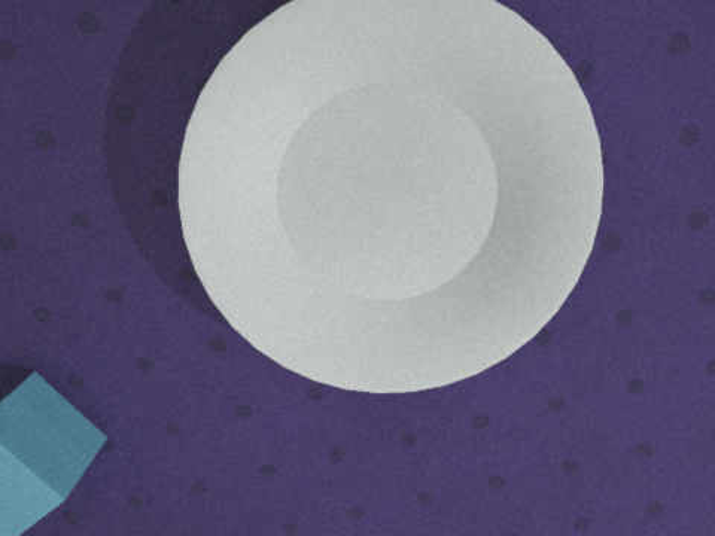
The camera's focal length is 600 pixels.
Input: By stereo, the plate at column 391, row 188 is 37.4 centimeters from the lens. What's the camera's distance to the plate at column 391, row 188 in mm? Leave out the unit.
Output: 374
